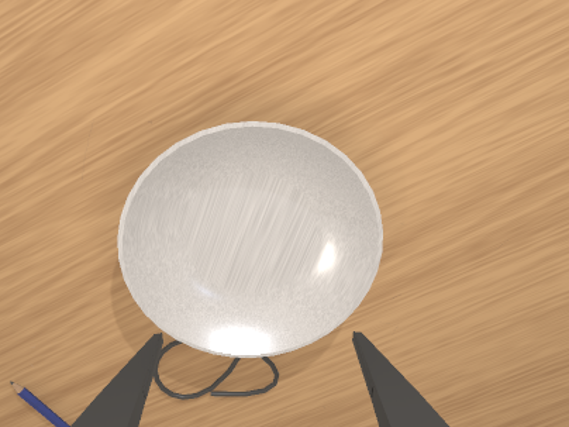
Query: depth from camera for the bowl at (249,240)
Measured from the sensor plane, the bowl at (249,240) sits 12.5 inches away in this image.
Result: 12.5 inches.
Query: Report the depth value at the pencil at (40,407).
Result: 13.9 inches.
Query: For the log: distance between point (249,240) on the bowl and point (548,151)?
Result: 8.7 inches.
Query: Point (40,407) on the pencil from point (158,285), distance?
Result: 6.8 inches.
